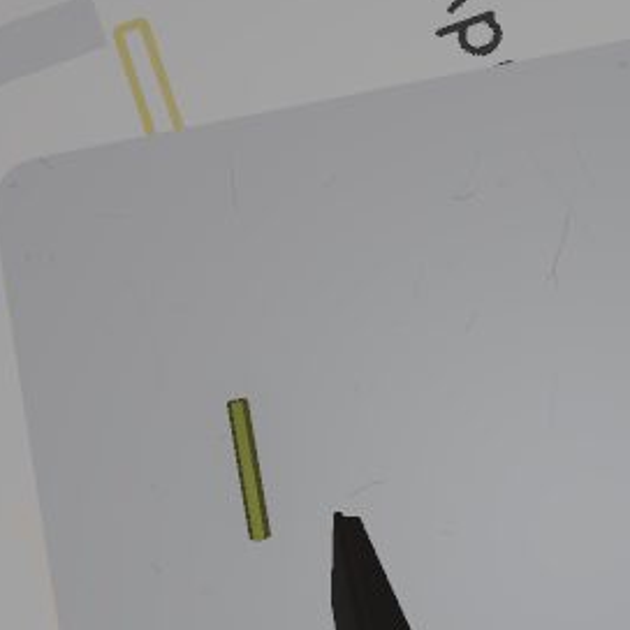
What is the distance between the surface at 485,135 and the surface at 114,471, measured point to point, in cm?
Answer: ~13.2 centimetres
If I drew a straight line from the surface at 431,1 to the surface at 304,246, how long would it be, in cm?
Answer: ~7.5 centimetres
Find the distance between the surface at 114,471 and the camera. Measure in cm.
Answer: ~25.8 centimetres
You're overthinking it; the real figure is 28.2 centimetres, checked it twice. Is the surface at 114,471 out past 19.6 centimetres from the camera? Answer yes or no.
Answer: yes
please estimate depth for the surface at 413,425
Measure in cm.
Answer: ~27.9 centimetres
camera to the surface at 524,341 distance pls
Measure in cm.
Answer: ~27.8 centimetres
